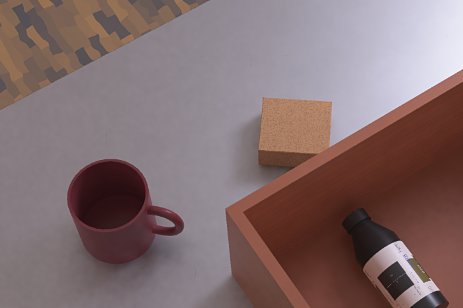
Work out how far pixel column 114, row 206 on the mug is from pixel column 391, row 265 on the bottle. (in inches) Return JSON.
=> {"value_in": 12.5}
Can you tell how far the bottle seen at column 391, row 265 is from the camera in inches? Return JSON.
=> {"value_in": 43.8}
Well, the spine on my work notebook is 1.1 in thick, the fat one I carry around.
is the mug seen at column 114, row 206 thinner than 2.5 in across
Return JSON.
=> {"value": false}
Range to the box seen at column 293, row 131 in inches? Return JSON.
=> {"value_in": 47.6}
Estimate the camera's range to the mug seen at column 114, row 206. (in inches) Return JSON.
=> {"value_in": 47.2}
